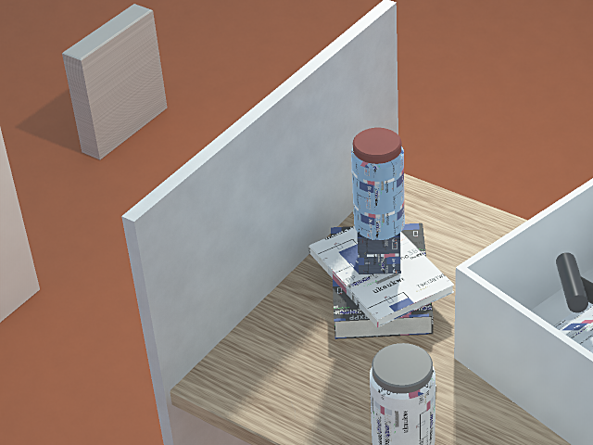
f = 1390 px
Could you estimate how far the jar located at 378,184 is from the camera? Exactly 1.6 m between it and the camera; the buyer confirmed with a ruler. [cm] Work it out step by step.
Depth ≈ 160.0 cm (given)
No estimate is needed, so the answer is 160.0 cm.
